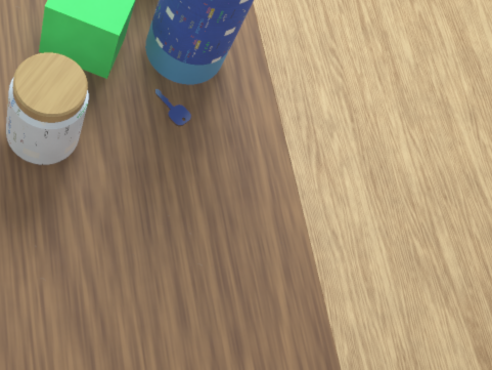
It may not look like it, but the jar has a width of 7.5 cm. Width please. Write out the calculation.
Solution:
Real size = 7.5 cm (from the question)
So the width is 7.5 cm.
